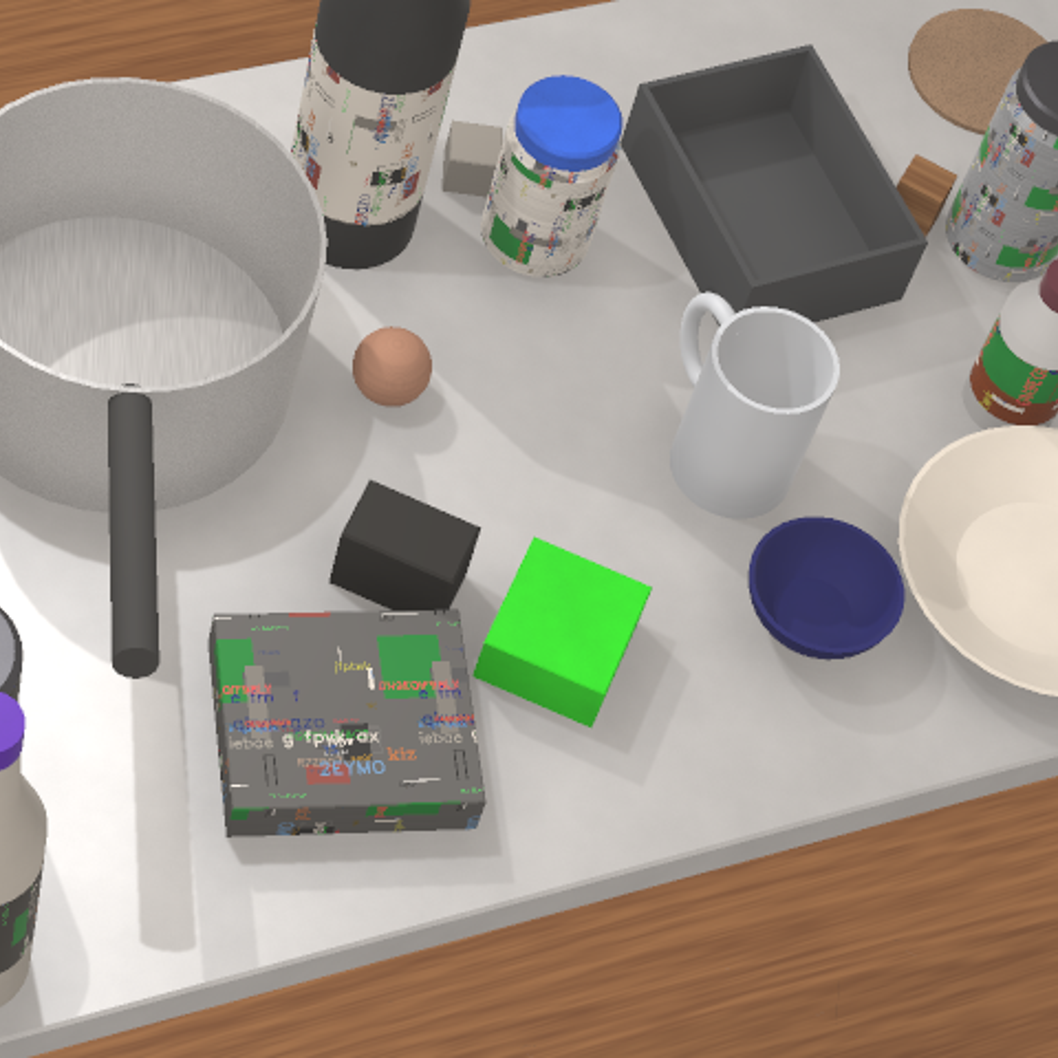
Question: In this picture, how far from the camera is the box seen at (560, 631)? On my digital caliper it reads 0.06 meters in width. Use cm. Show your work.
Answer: True size: about 6.0 cm (your figure)
Edge pixels: (502, 605), (619, 657)
Size in the image = sqrt((619 - 502)^2 + (657 - 605)^2) = 128 px
Focal length: about 3310 px
Depth = focal length * true size / size in the image = 3310 * 6.0 / 128 = 155.2 cm
